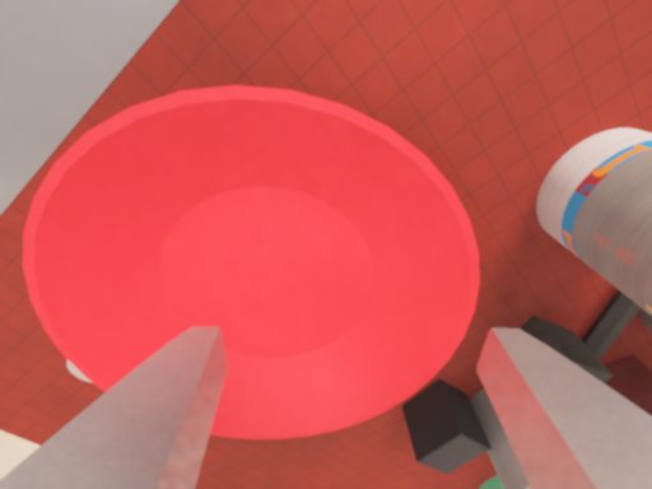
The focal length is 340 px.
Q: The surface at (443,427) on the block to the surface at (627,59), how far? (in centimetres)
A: about 16.2 centimetres
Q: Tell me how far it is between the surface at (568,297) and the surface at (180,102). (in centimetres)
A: about 17.6 centimetres
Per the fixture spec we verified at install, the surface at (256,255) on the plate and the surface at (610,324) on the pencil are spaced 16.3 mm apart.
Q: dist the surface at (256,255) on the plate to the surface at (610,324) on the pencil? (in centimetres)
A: I think there's been a mix-up: it looks like 16.3 centimetres, not 16.3 mm.
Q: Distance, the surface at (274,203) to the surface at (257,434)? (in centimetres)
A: about 11.2 centimetres
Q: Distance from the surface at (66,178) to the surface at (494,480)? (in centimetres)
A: about 30.6 centimetres
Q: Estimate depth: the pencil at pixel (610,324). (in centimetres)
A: about 15.6 centimetres
